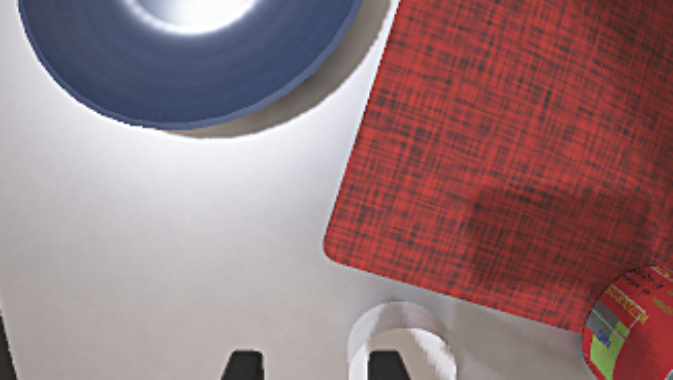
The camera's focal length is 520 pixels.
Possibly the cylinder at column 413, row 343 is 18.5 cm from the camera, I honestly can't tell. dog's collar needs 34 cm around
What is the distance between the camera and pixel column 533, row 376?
Approximately 26 cm

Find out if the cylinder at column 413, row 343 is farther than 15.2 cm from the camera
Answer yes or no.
Yes

